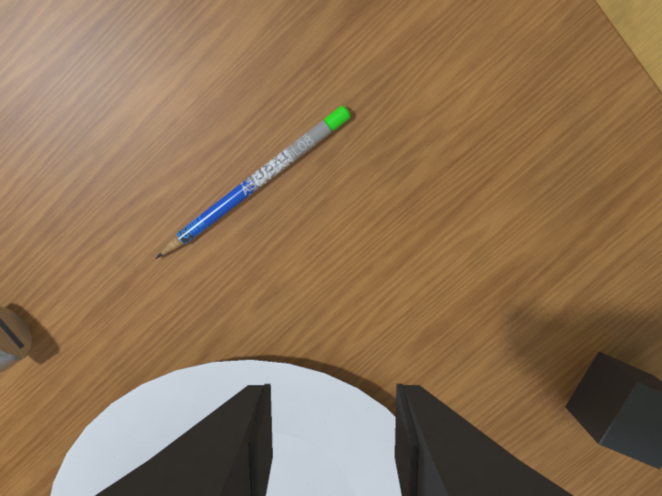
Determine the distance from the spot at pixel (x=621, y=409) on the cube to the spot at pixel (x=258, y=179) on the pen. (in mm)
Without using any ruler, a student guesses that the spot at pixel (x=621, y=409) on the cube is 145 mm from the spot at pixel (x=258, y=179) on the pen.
202 mm or so.

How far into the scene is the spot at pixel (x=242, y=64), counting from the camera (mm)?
It's roughly 245 mm from the lens.

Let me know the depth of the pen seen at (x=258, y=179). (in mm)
Close to 250 mm.

